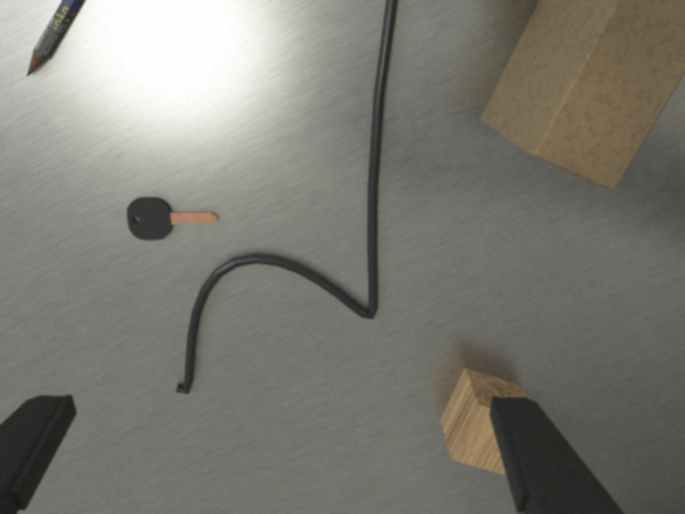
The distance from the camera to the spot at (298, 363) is 36.3 centimetres.
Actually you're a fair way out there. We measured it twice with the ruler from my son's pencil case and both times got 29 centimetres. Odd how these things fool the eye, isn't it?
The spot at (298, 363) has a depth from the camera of 29 centimetres.
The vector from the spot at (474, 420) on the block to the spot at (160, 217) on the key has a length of 15.9 centimetres.
